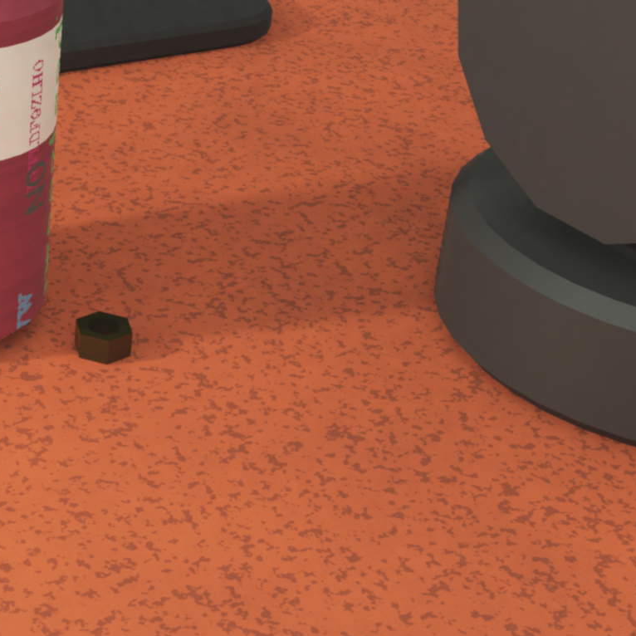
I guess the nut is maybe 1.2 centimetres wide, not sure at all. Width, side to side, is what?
1.4 centimetres

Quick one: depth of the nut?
42.9 centimetres

